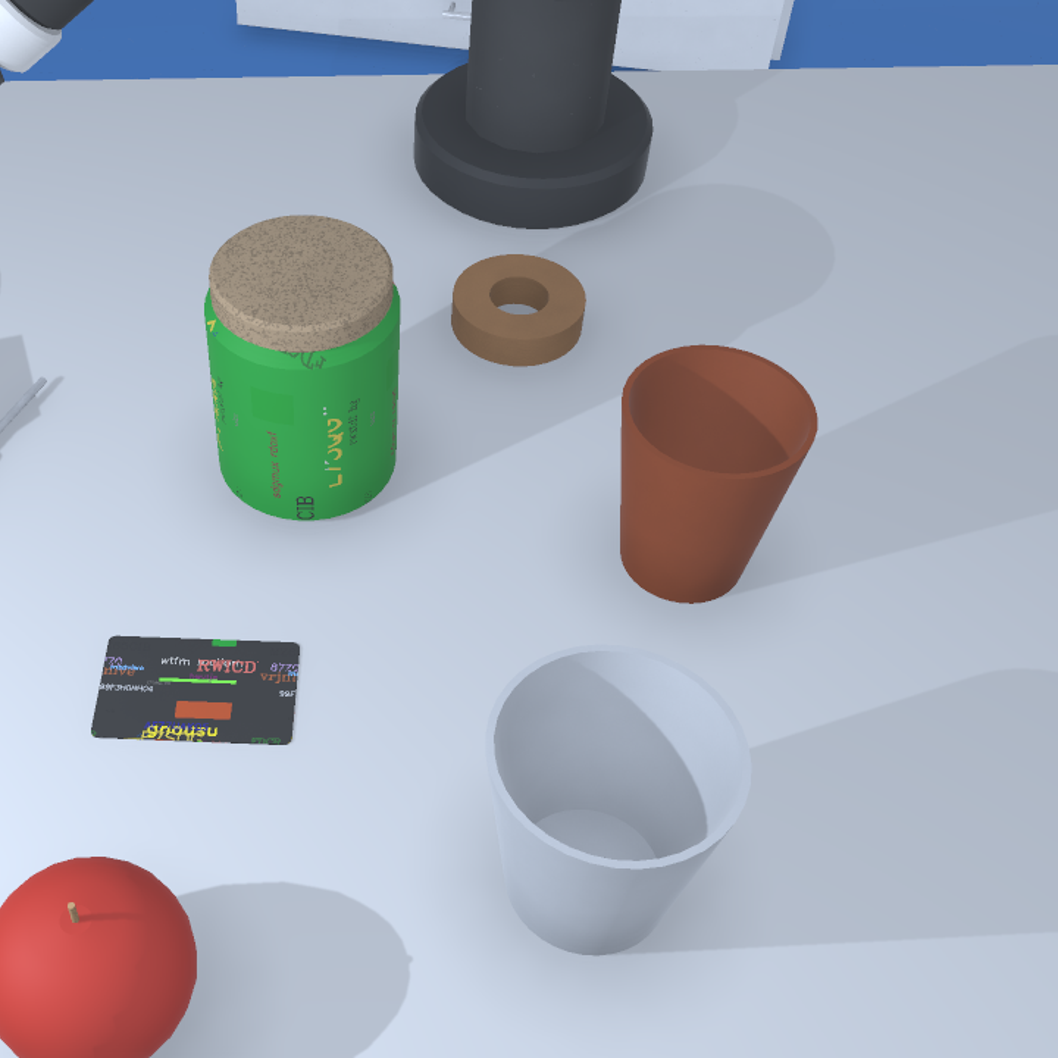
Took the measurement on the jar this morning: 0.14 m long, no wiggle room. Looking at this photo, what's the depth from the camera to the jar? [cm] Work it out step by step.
Physical span ≈ 14.0 cm (your figure)
Opposite edges: (302, 215), (302, 519)
Apparent span = 519 - 215 = 304 px
Focal length ≈ 1460 px
Distance from the camera = focal length · physical span / apparent span = 1460 · 14.0 / 304 = 67.2 cm
